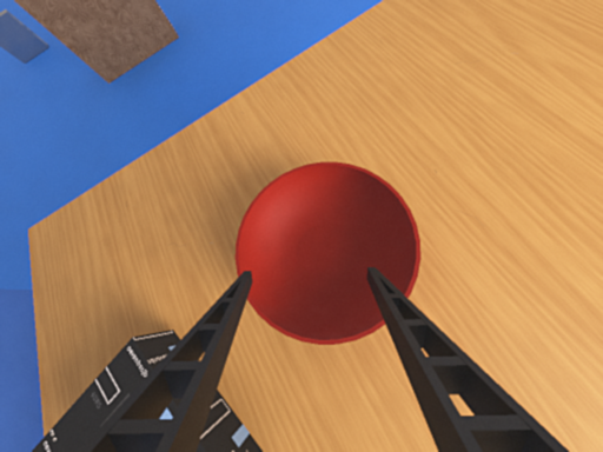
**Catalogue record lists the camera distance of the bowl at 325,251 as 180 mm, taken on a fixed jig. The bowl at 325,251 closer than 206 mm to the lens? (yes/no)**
yes

